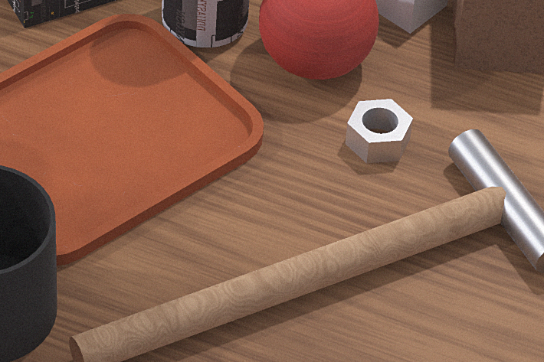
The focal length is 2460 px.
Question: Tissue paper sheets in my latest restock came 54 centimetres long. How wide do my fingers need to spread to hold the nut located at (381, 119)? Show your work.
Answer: Depth ≈ 163.5 cm
Edges: (346, 130), (411, 130)
Span in pixels = 411 − 346 = 65 px
Physical span = depth × span in pixels ÷ focal length = 163.5 × 65 ÷ 2460 = 4.3 cm
